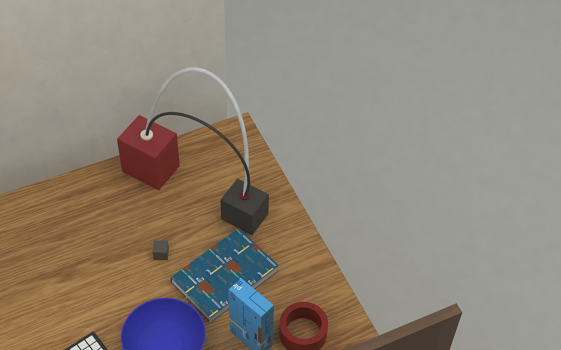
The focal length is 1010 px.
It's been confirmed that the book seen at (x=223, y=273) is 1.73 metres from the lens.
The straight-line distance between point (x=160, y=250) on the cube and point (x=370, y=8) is 1.36 metres.
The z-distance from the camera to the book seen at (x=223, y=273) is 1.73 metres.
